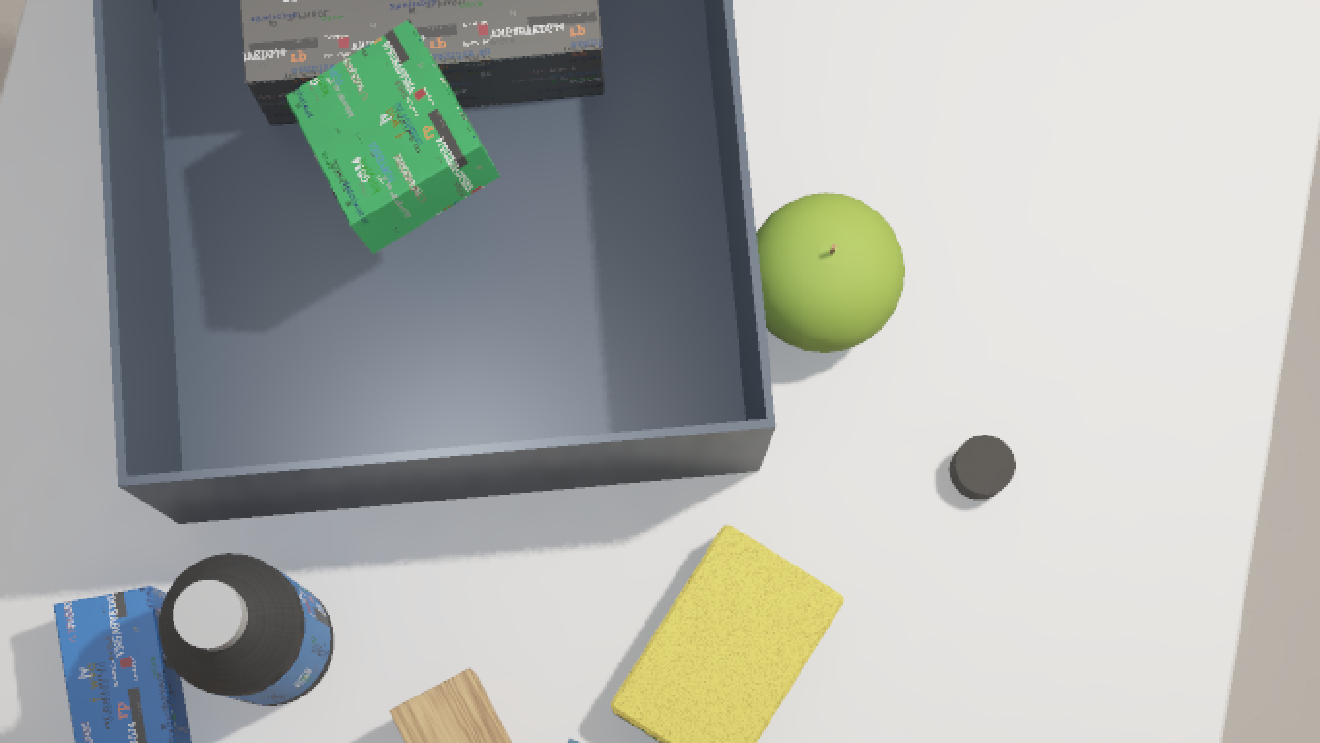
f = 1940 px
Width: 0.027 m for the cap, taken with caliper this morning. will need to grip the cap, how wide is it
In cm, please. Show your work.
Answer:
Actual size ≈ 2.7 cm, as given
No estimate is needed, so the answer is 2.7 cm.
